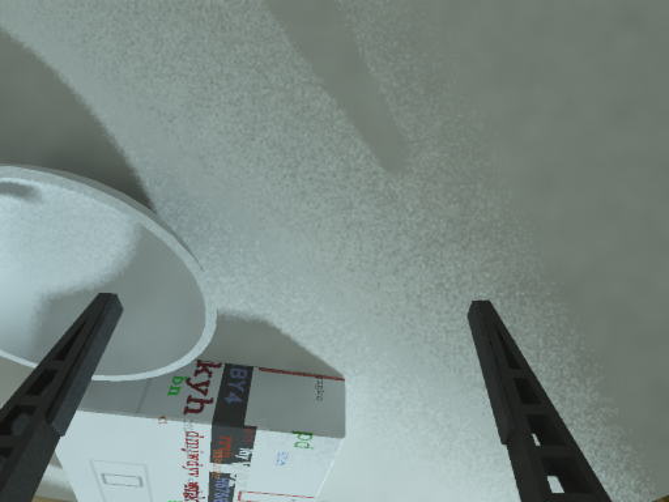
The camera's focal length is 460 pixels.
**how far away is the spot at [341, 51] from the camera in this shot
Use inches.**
3.9

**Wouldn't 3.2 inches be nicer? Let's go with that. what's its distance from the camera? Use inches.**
3.9

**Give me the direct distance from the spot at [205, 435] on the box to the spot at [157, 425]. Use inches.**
0.7

